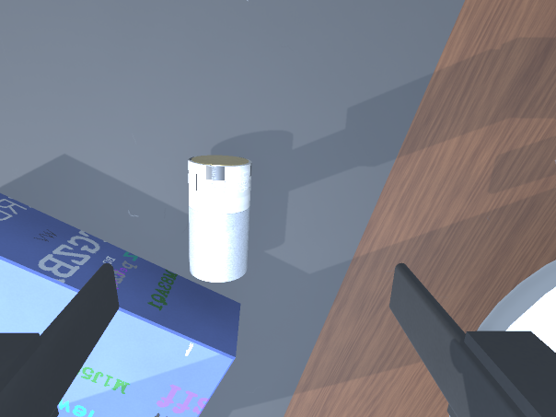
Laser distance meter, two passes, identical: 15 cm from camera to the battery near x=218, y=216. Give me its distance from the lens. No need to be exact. 15 cm.
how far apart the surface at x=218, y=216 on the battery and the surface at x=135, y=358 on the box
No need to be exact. Approx. 7 cm.
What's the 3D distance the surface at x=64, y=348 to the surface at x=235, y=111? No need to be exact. Approx. 12 cm.
